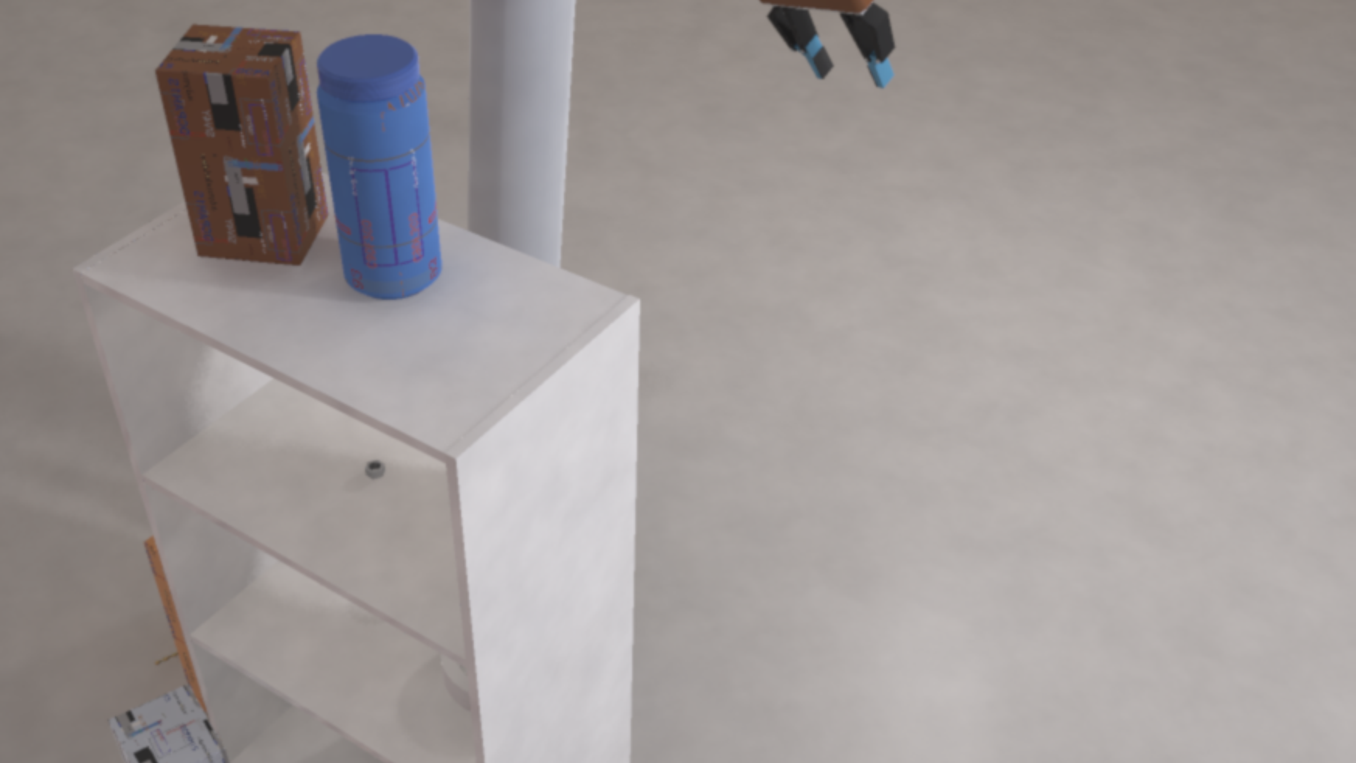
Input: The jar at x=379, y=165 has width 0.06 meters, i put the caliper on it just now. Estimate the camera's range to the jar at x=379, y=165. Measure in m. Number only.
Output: 0.83
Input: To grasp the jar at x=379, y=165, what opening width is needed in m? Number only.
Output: 0.06
